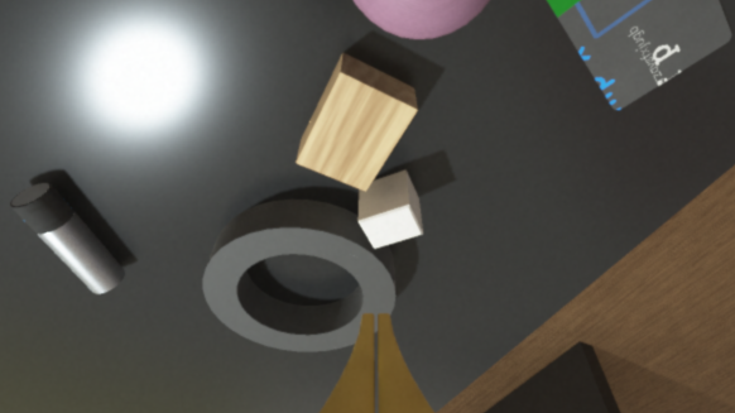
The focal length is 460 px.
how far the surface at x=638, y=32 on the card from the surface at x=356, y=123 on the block 12.9 centimeters
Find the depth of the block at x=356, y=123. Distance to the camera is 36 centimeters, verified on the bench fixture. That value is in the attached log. 36 centimeters
